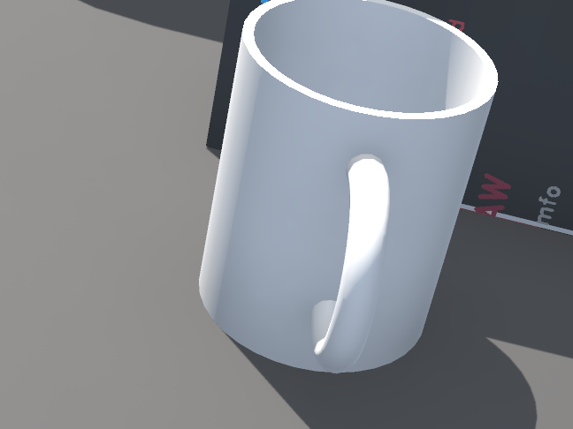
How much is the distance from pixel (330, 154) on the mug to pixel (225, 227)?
Around 1.9 in
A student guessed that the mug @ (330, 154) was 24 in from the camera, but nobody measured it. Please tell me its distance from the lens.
Around 13.4 in
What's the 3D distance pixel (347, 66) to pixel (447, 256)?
Around 3.1 in
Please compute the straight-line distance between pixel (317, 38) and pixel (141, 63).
Around 5.3 in
